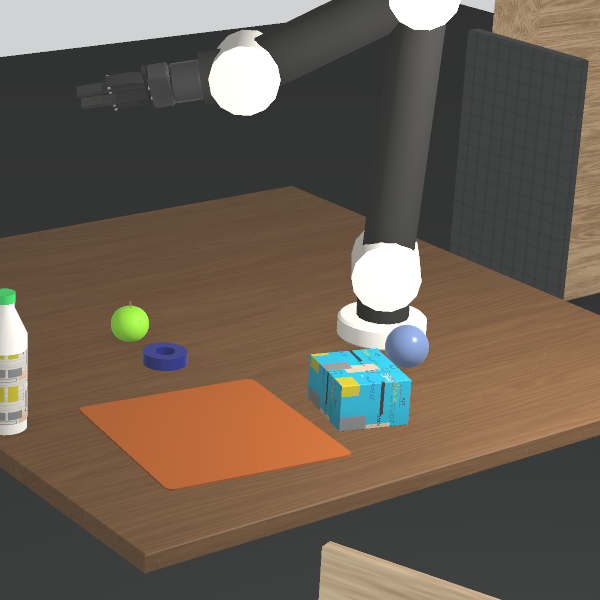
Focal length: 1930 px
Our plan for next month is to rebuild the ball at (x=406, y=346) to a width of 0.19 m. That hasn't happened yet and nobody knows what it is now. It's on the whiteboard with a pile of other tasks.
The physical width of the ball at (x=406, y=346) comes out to 0.06 m.
